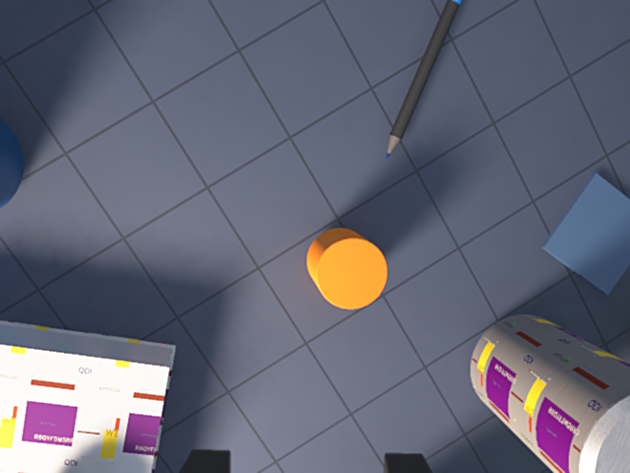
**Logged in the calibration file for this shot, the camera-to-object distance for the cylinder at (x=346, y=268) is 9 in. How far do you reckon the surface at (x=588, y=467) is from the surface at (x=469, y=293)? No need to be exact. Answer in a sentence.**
The Euclidean distance from the surface at (x=588, y=467) to the surface at (x=469, y=293) measures 4 in.

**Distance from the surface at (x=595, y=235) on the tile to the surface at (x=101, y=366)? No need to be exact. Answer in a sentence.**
A straight line from the surface at (x=595, y=235) on the tile to the surface at (x=101, y=366) would be 9 in long.

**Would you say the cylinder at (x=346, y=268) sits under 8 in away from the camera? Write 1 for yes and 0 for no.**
0

